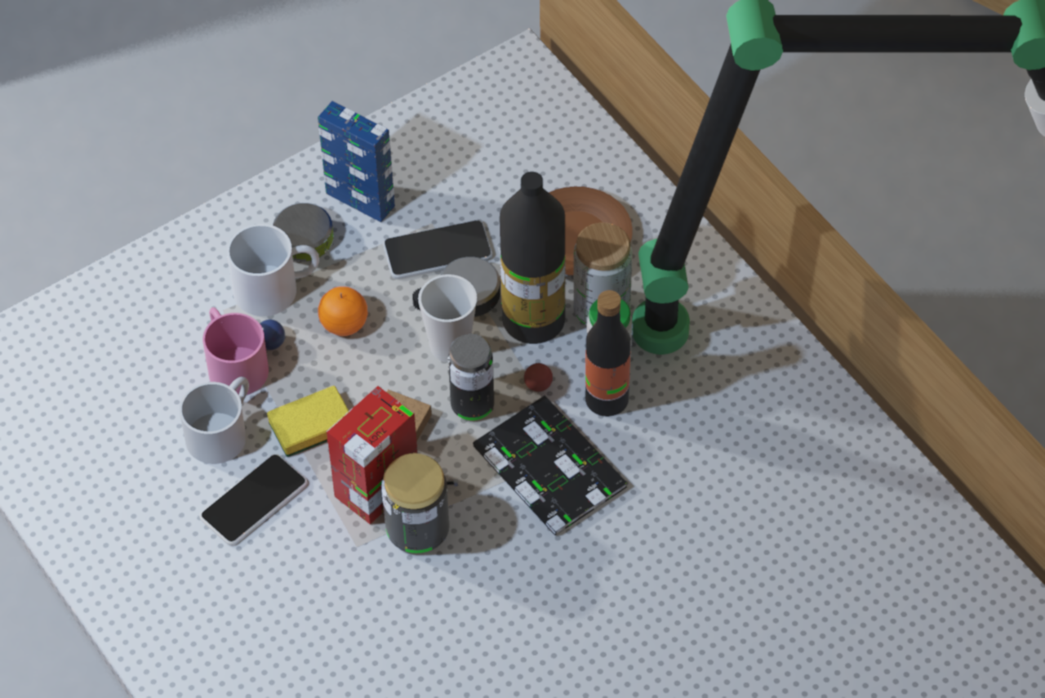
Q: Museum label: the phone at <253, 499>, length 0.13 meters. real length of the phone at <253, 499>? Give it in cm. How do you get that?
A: Physical span ≈ 13.0 cm (from the question)
No estimate is needed, so the answer is 13.0 cm.
